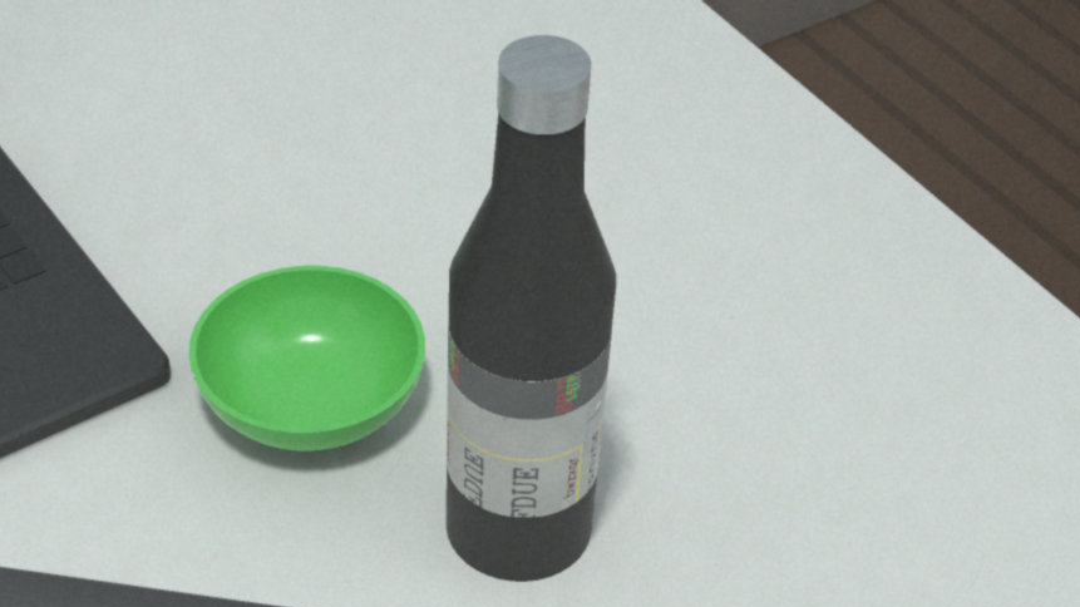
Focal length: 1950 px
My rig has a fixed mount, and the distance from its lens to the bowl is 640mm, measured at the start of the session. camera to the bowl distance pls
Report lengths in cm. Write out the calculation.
Depth = 64.0 cm (your figure)
No estimate is needed, so the answer is 64.0 cm.
